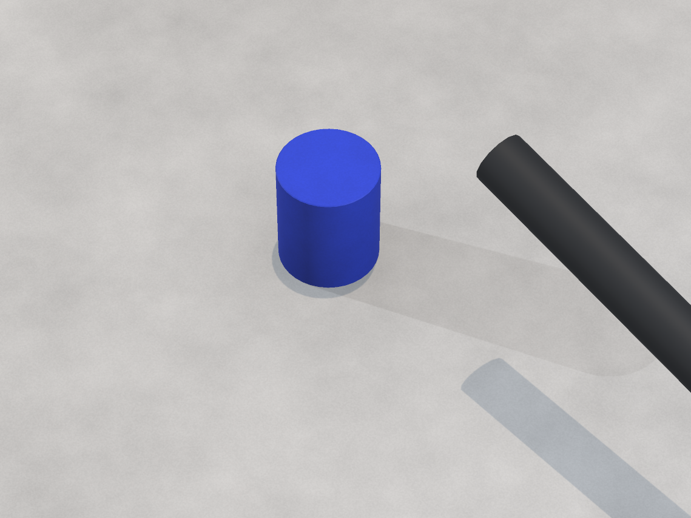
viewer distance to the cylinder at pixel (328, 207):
858 millimetres
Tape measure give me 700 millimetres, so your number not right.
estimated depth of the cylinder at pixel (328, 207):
700 millimetres
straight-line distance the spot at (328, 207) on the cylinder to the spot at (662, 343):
137 millimetres
